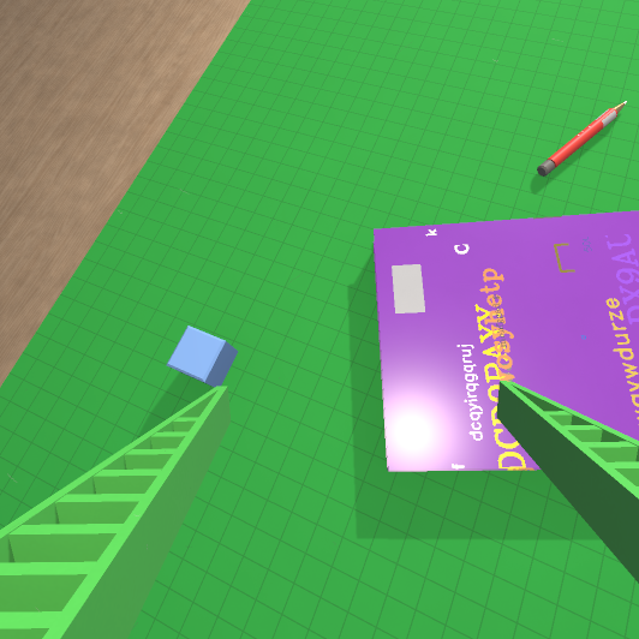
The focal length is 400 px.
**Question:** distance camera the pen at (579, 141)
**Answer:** 11 inches

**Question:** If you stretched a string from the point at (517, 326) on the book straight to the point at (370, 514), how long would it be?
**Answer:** 5 inches

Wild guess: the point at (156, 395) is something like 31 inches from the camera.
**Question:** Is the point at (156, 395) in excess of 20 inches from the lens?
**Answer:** no

